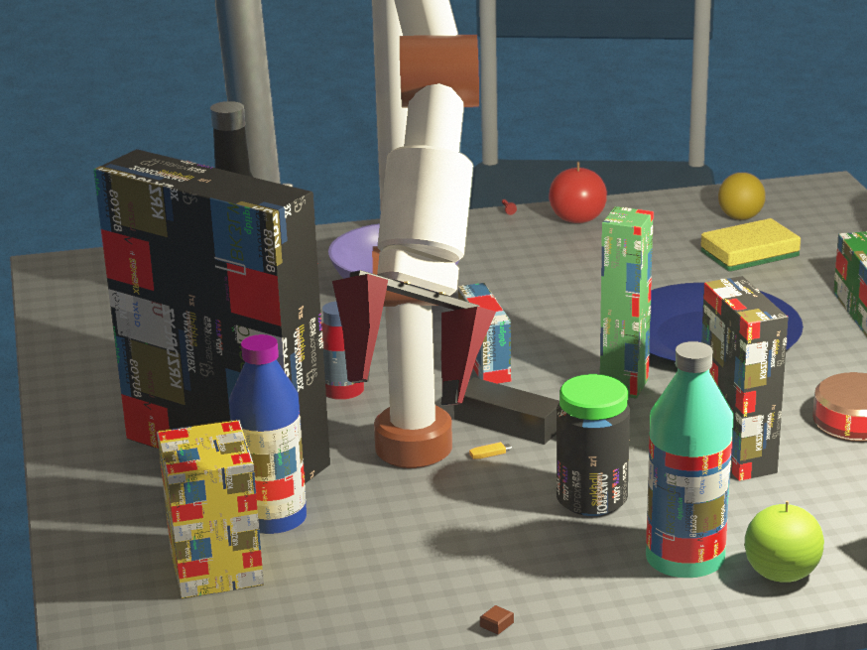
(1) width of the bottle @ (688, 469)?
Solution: 0.07 metres
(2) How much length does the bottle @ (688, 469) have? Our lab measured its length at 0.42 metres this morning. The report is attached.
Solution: 0.42 metres
